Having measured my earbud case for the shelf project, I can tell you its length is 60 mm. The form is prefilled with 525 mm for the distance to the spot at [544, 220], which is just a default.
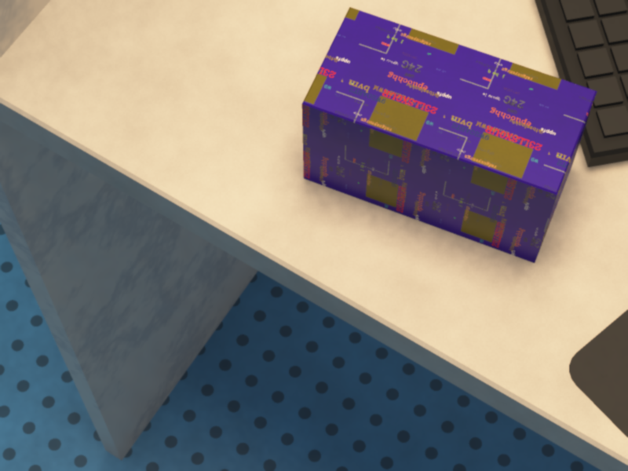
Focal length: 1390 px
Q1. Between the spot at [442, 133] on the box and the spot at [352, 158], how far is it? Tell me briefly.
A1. 57 mm

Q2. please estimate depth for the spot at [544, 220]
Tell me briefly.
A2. The spot at [544, 220] sits about 684 mm away.

